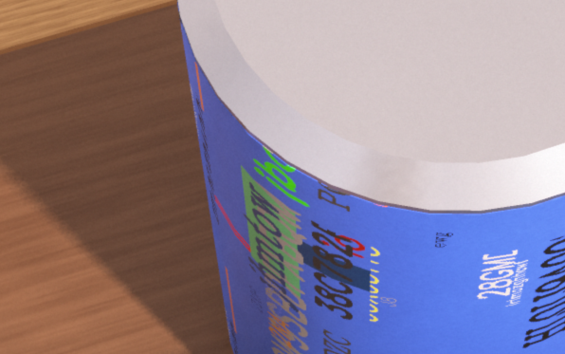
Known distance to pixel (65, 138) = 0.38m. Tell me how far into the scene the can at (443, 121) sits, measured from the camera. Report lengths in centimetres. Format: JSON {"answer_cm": 24.2}
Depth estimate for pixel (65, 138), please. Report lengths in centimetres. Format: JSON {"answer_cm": 38}
